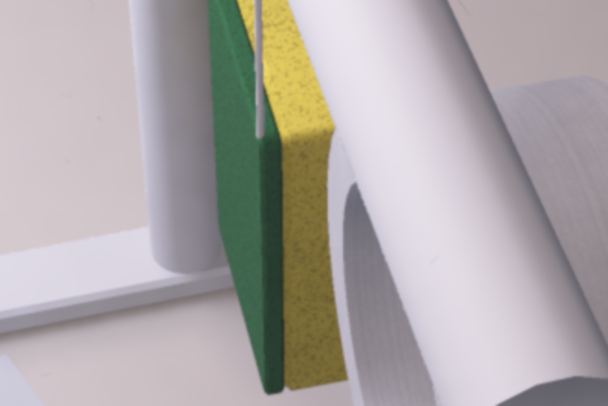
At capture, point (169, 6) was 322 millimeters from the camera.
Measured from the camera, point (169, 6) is 322 millimeters away.
